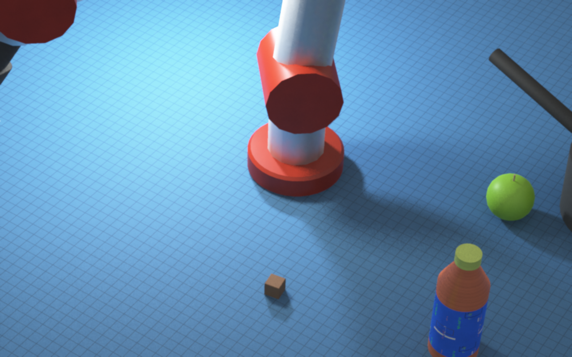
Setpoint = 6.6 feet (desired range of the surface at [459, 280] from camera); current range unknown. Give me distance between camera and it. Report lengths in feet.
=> 5.1 feet
